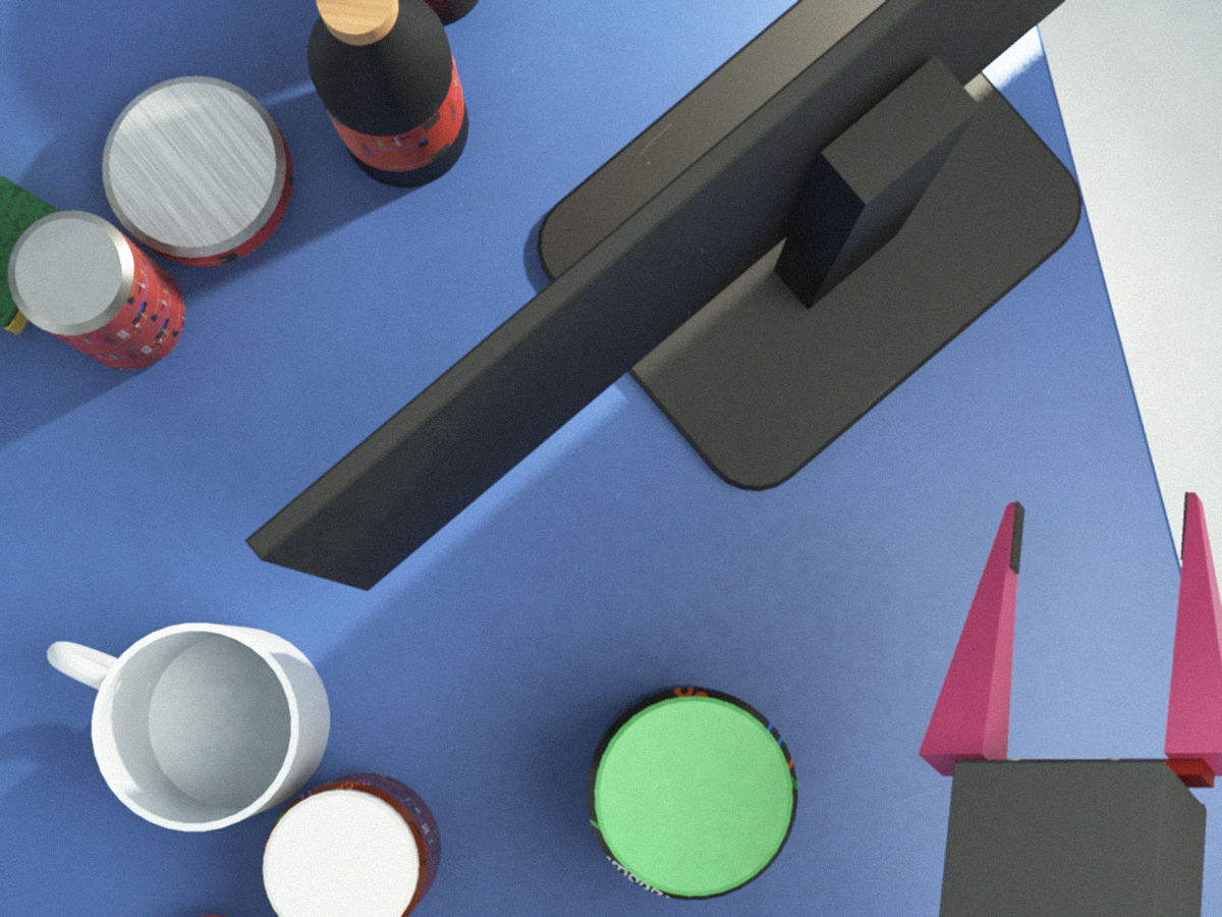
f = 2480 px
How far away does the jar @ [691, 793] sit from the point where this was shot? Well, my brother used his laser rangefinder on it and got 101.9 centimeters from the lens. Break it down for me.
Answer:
Distance from the camera = 101.9 cm (from the question)
There's nothing to calculate: the depth is 101.9 cm.
